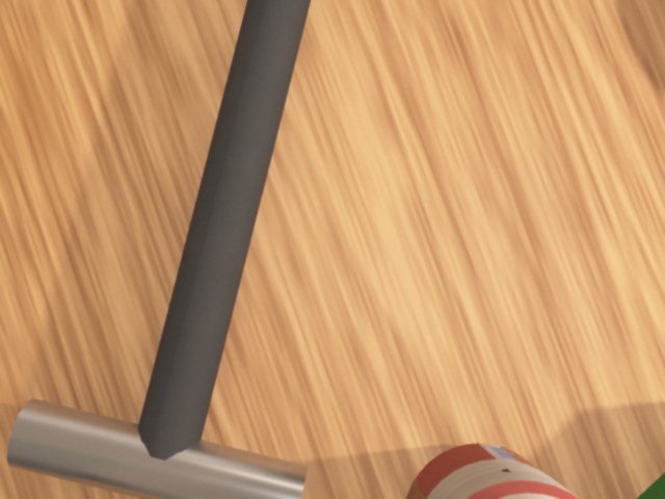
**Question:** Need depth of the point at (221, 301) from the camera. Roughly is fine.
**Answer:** 0.32 m

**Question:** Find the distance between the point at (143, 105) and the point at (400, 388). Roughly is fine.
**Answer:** 0.16 m

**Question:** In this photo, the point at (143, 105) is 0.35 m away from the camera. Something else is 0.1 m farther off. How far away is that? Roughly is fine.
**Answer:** 0.45 m

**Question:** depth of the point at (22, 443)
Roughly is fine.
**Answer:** 0.31 m

